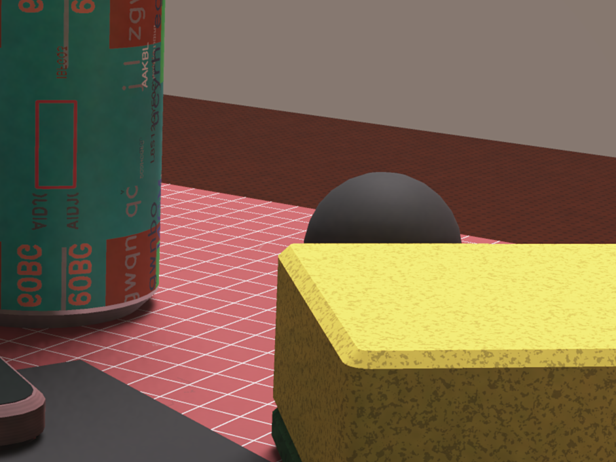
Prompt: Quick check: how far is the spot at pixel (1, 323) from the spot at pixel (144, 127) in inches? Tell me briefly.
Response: Estimated: 2 in.

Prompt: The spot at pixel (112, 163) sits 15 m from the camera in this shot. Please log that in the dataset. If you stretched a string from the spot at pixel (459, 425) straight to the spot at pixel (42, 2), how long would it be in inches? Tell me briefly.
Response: ~6 in

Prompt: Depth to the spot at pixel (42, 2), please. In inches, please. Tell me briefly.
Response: Close to 14 in.

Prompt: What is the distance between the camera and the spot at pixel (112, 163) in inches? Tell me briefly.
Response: It looks closer to 15 in, so I'd double-check that 15 m.

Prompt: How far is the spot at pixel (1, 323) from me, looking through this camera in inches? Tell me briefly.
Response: The depth is 15 in.

